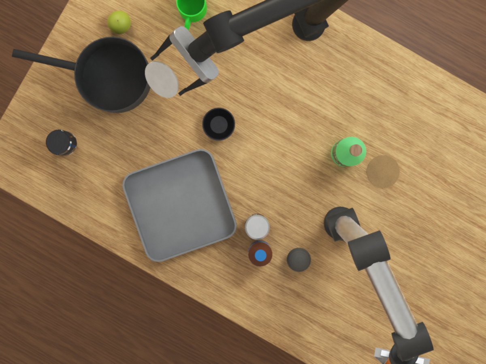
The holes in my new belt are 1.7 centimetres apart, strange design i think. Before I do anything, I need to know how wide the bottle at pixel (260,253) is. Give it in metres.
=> The bottle at pixel (260,253) has a width of 0.06 metres.
